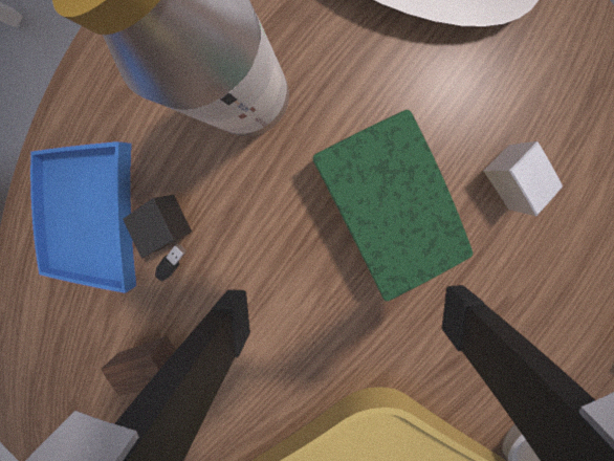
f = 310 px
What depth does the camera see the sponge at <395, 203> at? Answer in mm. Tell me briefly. 164 mm from the camera.
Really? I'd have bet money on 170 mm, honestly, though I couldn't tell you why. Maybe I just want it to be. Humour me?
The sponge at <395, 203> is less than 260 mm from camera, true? Yes
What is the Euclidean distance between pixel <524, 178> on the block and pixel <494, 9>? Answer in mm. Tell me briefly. It comes to 121 mm.
